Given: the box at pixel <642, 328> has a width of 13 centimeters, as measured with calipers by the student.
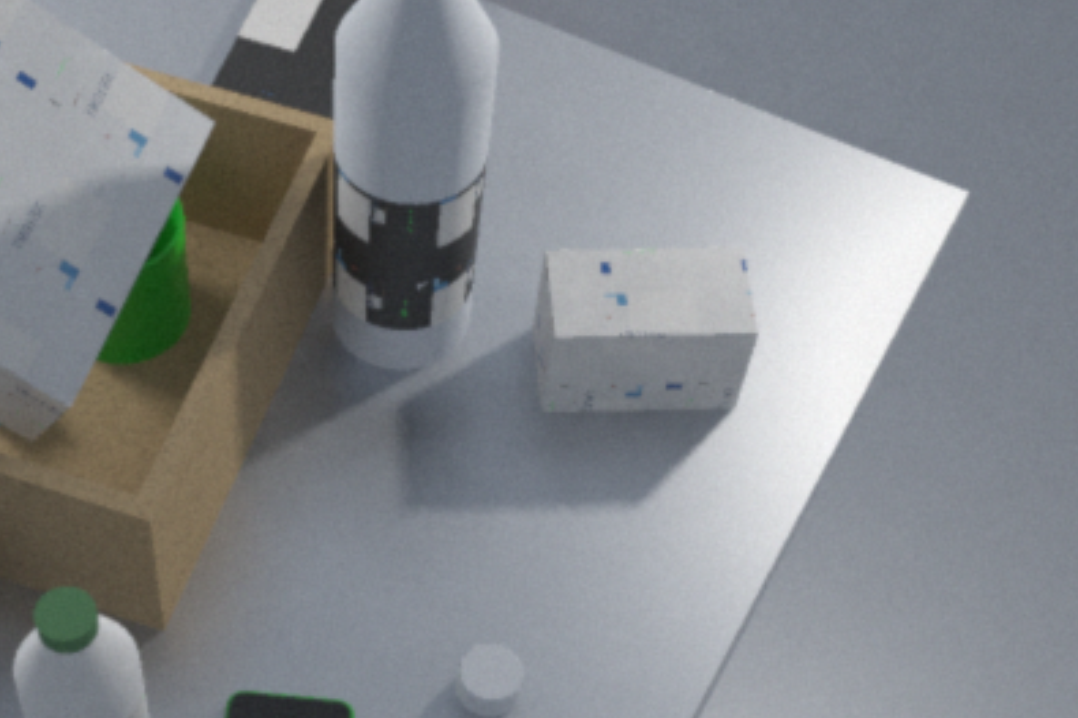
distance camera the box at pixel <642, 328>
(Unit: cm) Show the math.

Actual span = 13.0 cm (given)
Edges: (533, 330), (757, 330)
Span in the image = 757 - 533 = 224 px
Focal length ~ 1990 px
Distance from the camera = focal length * actual span / span in the image = 1990 * 13.0 / 224 = 115.5 cm
